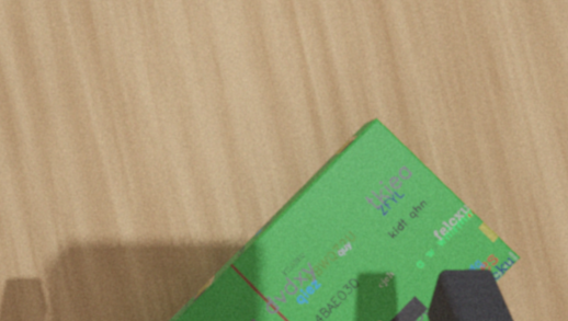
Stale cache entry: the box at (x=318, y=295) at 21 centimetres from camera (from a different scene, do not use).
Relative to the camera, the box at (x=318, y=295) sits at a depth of 18 centimetres.
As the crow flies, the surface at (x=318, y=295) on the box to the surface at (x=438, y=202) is 5 centimetres.
